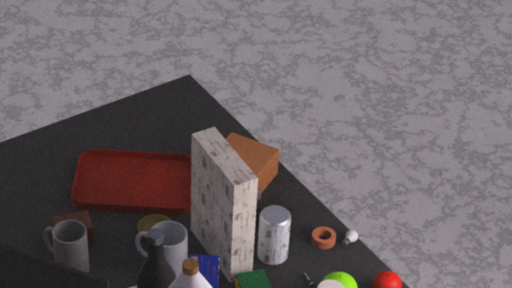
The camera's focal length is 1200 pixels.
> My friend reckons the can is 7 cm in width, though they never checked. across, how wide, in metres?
0.06 m
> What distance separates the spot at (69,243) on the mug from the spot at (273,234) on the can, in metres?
0.43 m
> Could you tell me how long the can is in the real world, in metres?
0.13 m
